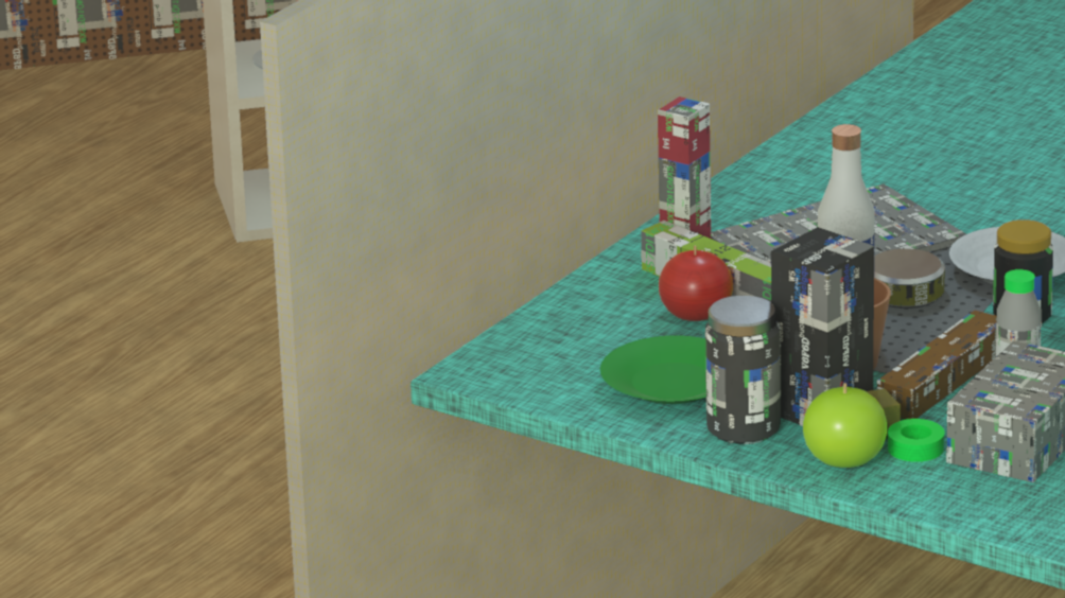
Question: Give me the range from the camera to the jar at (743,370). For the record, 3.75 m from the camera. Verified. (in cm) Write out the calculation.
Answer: Distance = 375.0 cm (your figure)
Answer: 375.0 cm
